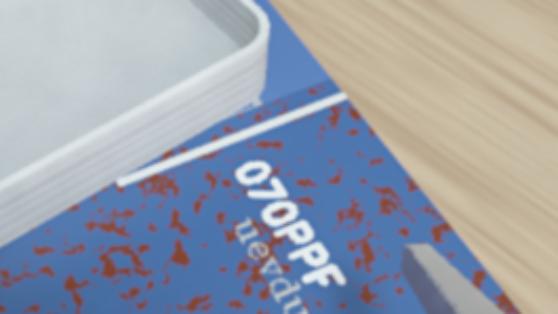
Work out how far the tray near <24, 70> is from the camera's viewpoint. 22.9 centimeters
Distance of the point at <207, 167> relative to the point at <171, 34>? 4.9 centimeters
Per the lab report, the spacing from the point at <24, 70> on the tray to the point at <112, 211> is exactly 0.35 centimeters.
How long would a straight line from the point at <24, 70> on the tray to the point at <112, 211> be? 0.35 centimeters can't be right. It looks like about 5.7 centimeters.
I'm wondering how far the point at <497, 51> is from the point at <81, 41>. 12.5 centimeters
